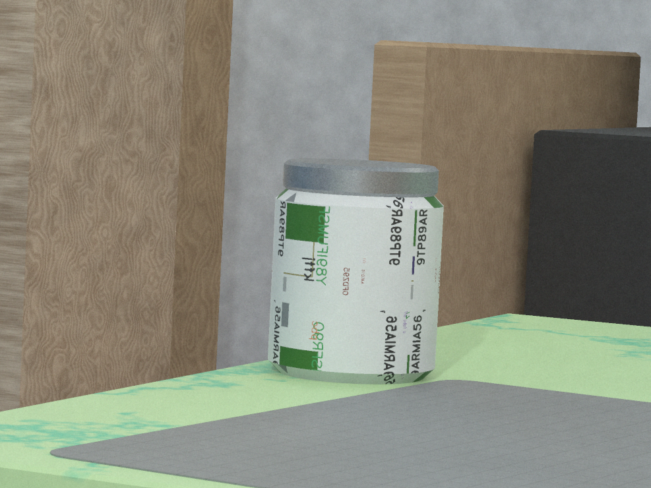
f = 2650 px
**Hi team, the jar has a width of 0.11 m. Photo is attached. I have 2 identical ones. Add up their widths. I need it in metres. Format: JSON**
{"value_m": 0.22}

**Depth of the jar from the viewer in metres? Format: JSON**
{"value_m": 1.71}

